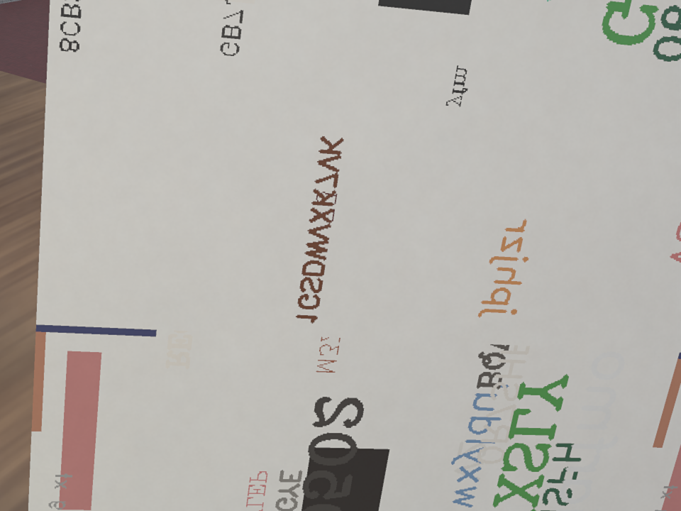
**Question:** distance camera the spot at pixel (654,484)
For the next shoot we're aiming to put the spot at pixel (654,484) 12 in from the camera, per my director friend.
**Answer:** The distance from the camera to the spot at pixel (654,484) is 10 in.

